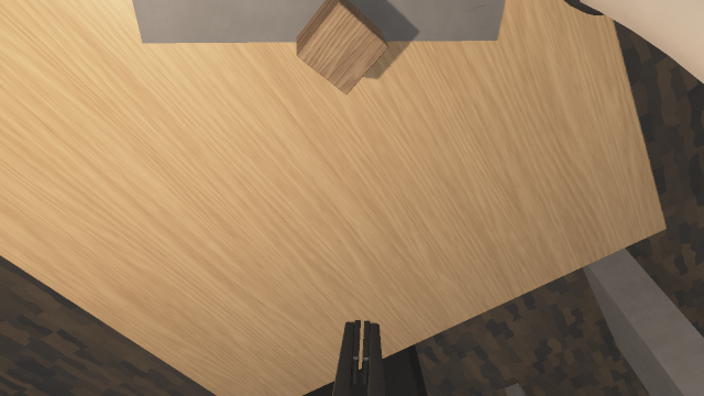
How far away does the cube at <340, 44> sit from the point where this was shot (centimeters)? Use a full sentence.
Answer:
In camera coordinates, the cube at <340, 44> has a depth of 39.4 cm.
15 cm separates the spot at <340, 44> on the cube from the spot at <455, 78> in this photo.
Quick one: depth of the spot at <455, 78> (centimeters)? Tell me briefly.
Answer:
The depth of the spot at <455, 78> is 48.5 cm.
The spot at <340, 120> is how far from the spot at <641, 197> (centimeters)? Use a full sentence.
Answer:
The direct distance between the spot at <641, 197> and the spot at <340, 120> works out to 41.5 cm.
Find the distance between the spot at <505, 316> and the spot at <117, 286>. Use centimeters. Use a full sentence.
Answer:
The segment joining the spot at <505, 316> and the spot at <117, 286> has a length of 172.1 cm.
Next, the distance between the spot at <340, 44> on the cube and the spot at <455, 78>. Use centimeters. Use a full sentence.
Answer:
The segment joining the spot at <340, 44> on the cube and the spot at <455, 78> has a length of 15 cm.
